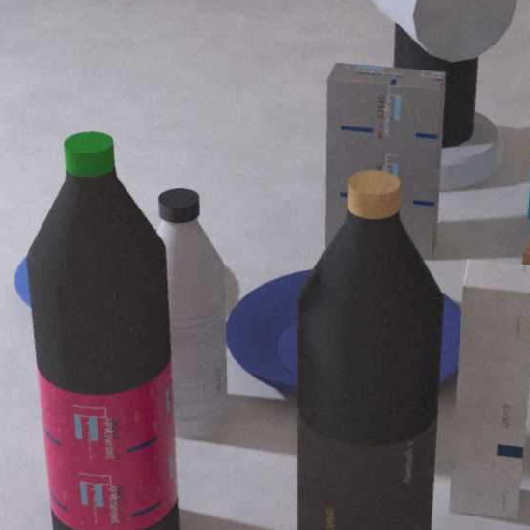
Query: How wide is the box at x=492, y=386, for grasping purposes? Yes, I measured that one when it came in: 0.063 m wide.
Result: 0.063 m.
